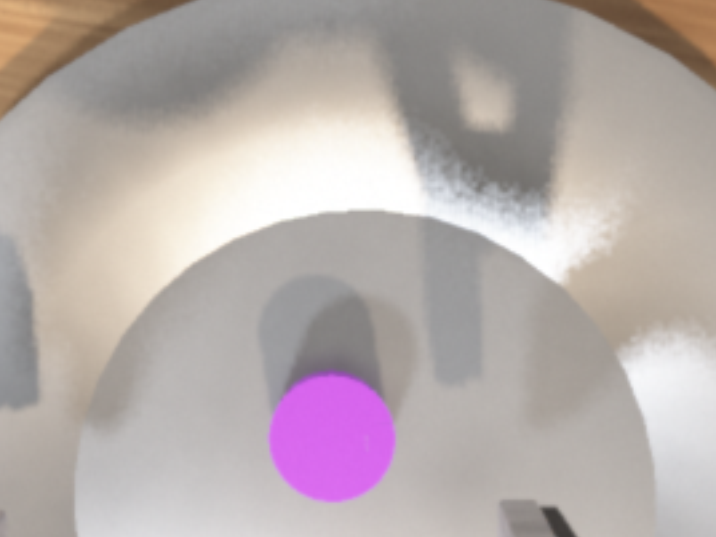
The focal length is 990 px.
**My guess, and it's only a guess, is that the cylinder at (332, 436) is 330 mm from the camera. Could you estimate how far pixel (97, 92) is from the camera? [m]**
Approx. 0.203 m.

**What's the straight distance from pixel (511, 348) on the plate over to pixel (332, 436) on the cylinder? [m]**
Approx. 0.048 m.

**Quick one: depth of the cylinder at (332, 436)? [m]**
Approx. 0.191 m.

